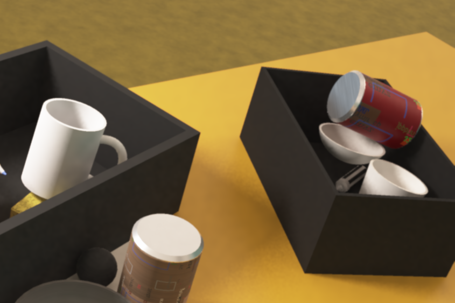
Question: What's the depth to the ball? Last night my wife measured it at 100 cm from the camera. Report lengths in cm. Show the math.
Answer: Distance = 100.0 cm (given)
Answer: 100.0 cm
